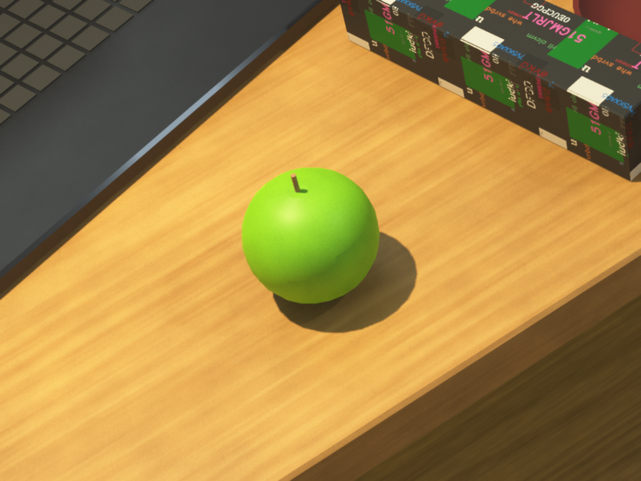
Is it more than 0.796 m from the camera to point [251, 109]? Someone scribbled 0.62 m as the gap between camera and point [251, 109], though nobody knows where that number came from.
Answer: yes
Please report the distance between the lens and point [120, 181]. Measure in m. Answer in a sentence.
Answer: Point [120, 181] sits 0.932 m from the camera.
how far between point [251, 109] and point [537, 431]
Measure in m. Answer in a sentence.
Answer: The distance from point [251, 109] to point [537, 431] is 0.869 m.
